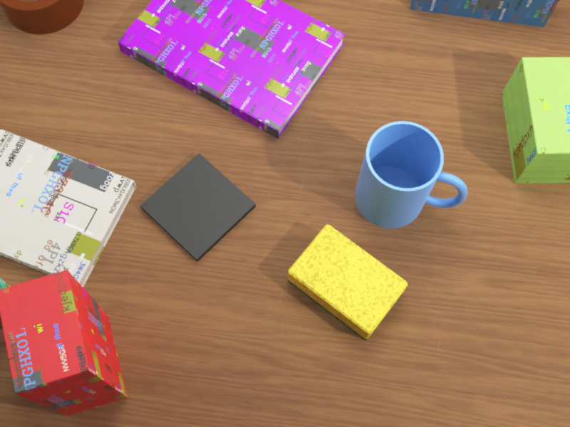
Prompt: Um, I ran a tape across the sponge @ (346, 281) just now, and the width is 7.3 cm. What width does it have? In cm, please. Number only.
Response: 7.3

